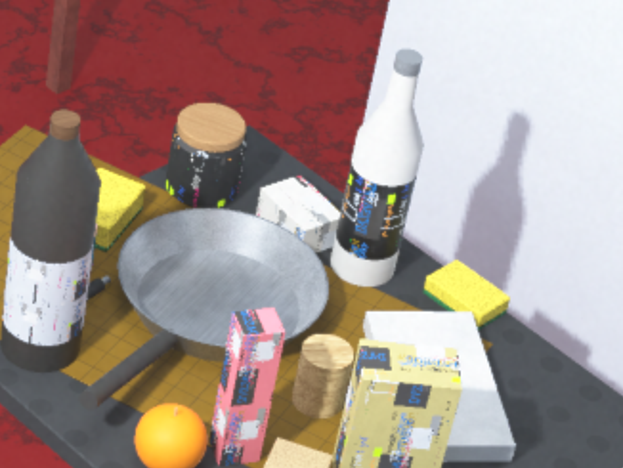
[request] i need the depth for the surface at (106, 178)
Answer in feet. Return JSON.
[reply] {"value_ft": 8.7}
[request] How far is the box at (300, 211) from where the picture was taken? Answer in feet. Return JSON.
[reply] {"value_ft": 8.7}
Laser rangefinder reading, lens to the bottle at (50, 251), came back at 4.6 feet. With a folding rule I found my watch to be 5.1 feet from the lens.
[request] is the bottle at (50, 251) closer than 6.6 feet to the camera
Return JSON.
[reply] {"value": true}
